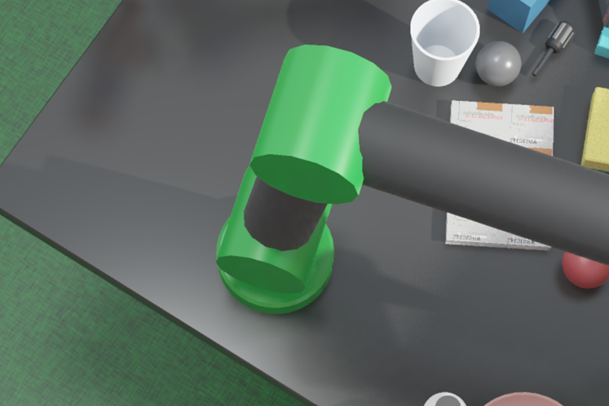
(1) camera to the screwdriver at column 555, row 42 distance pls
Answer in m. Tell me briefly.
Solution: It's 2.15 m away.
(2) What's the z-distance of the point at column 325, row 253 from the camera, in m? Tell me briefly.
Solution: Looks like 2.03 m.
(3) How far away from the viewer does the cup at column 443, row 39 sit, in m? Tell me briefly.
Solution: Looks like 2.15 m.
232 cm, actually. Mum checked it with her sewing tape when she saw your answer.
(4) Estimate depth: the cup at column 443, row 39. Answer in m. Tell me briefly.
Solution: The camera is 2.32 m from the cup at column 443, row 39.
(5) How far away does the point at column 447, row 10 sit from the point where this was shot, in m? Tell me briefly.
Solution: The depth is 2.26 m.
